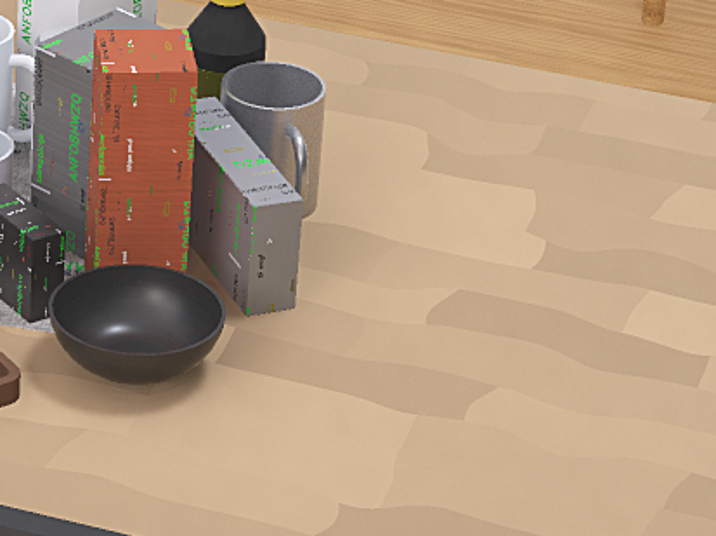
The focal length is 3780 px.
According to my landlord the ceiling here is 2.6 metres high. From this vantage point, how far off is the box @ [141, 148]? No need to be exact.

2.8 metres

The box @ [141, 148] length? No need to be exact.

0.2 metres

